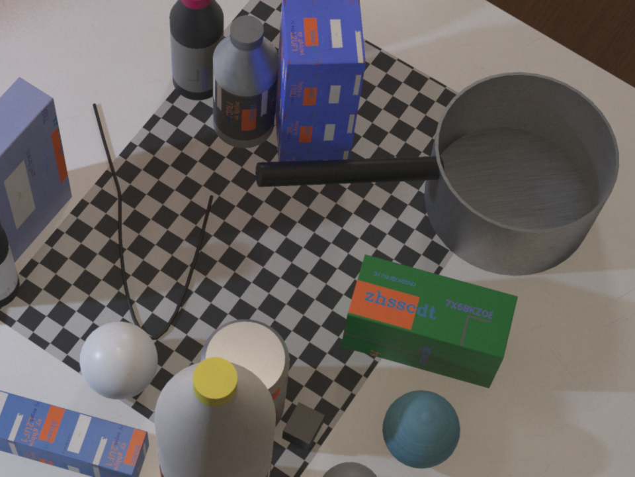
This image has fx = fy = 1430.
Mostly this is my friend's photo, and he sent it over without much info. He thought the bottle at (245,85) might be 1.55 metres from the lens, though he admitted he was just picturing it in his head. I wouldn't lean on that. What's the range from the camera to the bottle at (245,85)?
~1.3 metres.

